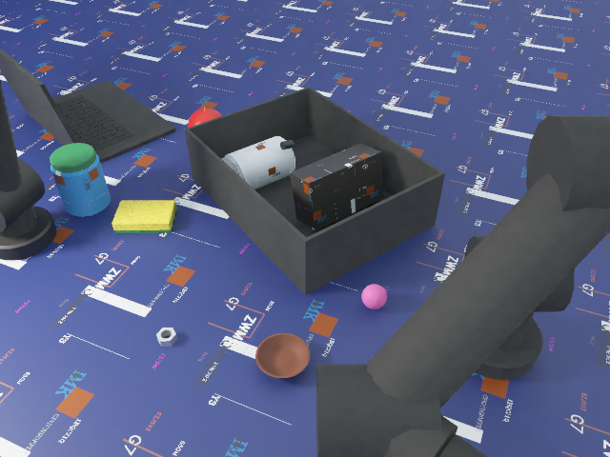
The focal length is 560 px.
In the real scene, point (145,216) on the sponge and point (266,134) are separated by 330 mm, point to point.
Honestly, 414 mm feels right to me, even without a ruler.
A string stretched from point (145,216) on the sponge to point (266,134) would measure 330 mm.
